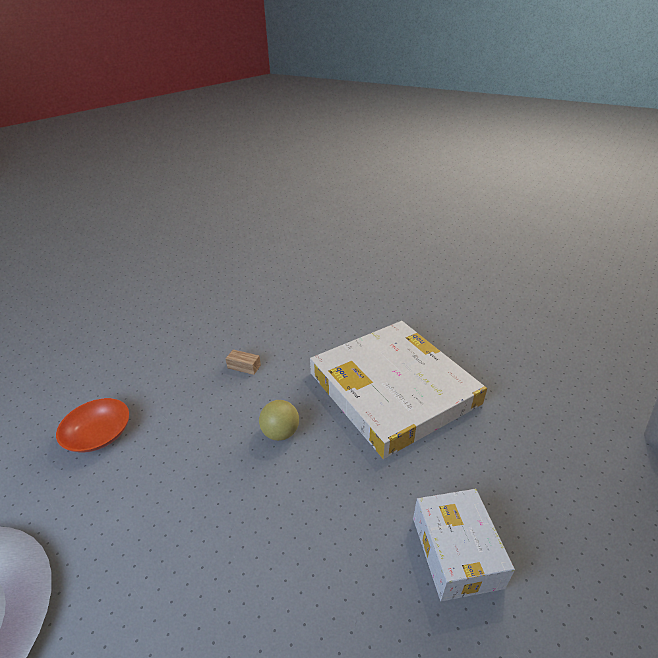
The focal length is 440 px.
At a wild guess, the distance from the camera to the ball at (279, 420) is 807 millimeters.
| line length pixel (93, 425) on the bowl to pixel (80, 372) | 147 millimeters |
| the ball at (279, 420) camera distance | 612 millimeters |
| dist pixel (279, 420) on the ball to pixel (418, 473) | 204 millimeters |
